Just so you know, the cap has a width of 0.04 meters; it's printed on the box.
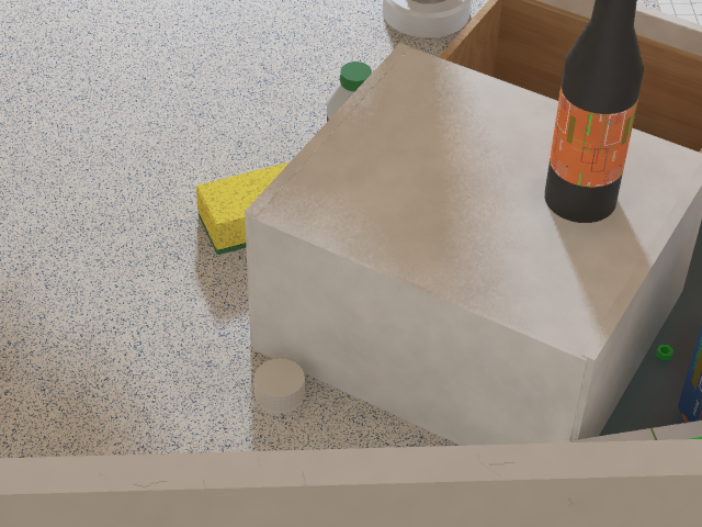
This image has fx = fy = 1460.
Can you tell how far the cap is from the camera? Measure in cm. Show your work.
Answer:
True size = 4.0 cm (from the question)
Edge pixels: (255, 385), (304, 385)
Apparent size = 304 − 255 = 49 px
Distance = focal length × true size ÷ apparent size = 1460 × 4.0 ÷ 49 = 119.2 cm
